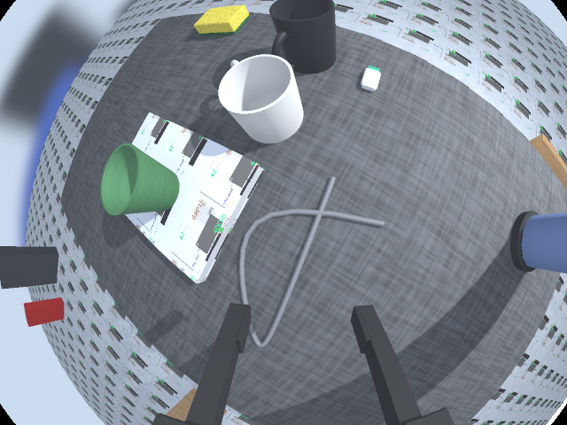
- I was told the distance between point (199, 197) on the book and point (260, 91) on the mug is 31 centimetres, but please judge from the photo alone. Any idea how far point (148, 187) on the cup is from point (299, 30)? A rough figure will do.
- 24 centimetres
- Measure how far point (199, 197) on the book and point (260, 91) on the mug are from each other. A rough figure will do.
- 16 centimetres
